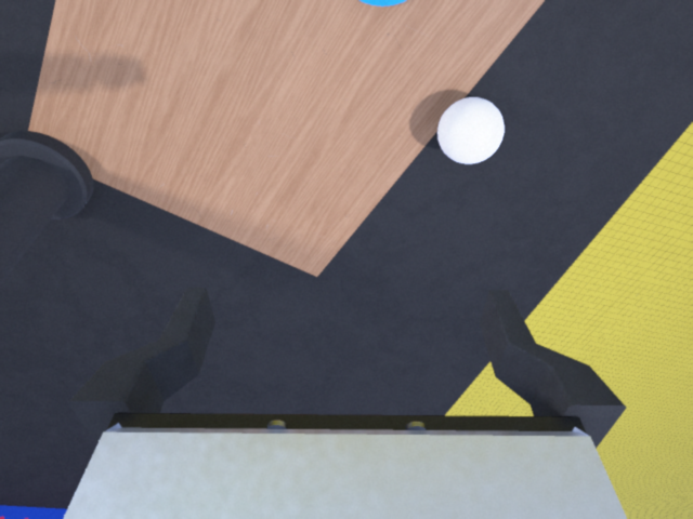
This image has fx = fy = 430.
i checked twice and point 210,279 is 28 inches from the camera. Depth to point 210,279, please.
28 inches.
